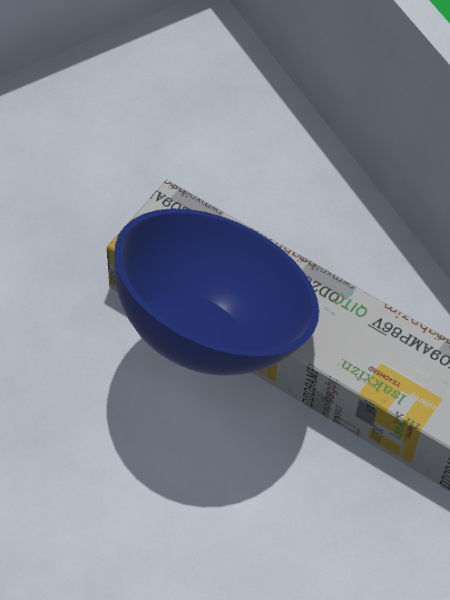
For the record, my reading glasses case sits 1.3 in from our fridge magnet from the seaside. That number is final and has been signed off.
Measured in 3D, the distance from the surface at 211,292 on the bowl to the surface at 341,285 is 2.3 in.
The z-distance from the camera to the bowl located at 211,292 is 25.8 in.
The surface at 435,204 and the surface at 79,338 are 6.8 in apart.
